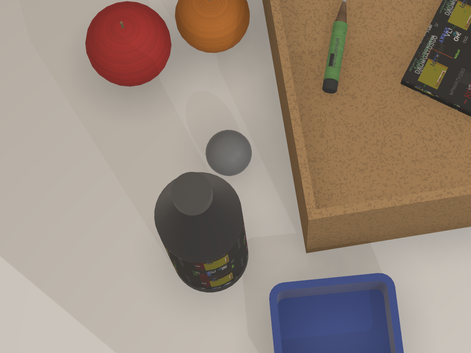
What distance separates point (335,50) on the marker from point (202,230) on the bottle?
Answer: about 28.9 cm
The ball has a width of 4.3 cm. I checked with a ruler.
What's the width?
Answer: 4.3 cm
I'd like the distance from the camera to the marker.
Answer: about 106.7 cm
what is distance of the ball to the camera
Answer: about 100.8 cm
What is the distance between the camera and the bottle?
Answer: about 84.8 cm
